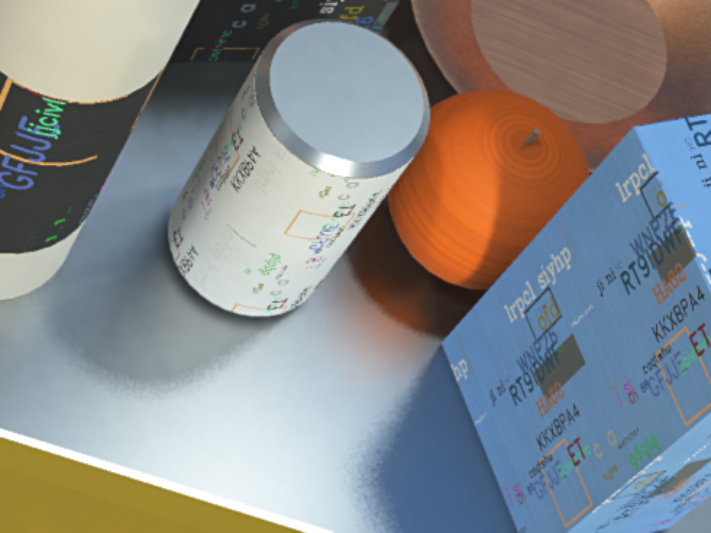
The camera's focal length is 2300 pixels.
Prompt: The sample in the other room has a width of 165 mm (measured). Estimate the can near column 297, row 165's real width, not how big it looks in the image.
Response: Around 63 mm, I'd say.

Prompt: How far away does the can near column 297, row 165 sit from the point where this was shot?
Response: The camera is 808 mm from the can near column 297, row 165.

